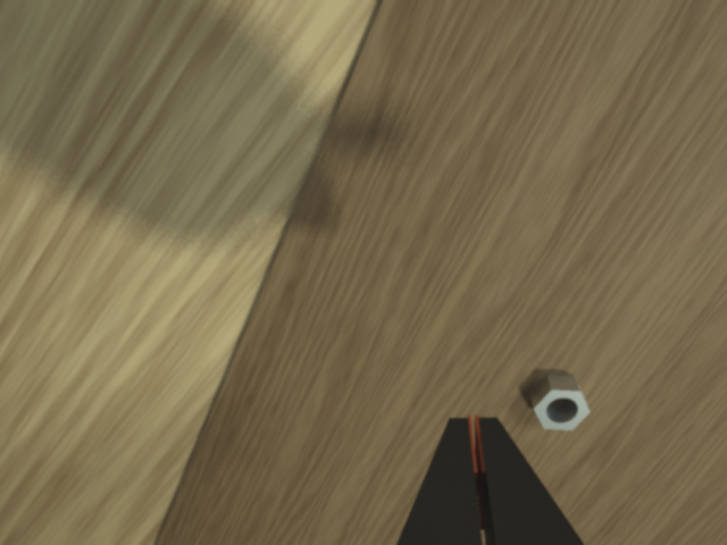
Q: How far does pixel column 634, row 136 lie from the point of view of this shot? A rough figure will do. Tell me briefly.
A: Its depth is about 20 centimetres.
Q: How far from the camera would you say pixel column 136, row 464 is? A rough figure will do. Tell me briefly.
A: 29 centimetres, roughly.
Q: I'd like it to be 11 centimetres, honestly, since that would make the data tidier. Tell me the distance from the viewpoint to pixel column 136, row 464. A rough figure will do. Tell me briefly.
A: Approximately 29 centimetres.
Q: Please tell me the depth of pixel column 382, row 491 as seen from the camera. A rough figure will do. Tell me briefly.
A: Roughly 28 centimetres.
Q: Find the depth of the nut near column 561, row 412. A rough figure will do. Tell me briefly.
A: Close to 25 centimetres.
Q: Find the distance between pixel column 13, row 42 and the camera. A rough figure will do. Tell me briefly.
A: Roughly 21 centimetres from the viewpoint.
